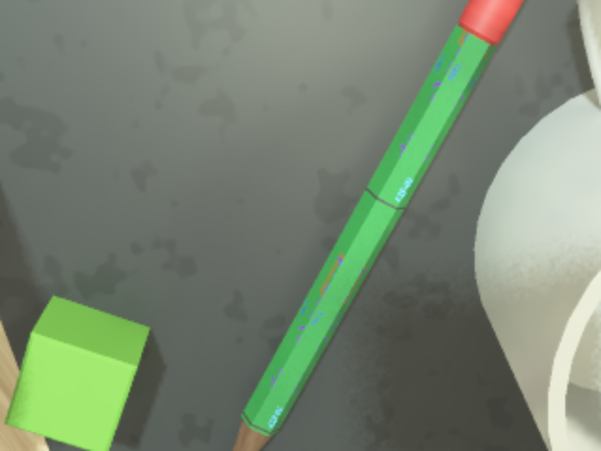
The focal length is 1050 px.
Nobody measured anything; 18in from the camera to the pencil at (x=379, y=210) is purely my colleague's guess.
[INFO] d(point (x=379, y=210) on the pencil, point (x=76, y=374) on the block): 3.1in
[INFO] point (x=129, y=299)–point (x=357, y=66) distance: 3.1in
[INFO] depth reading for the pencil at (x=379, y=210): 9.4in
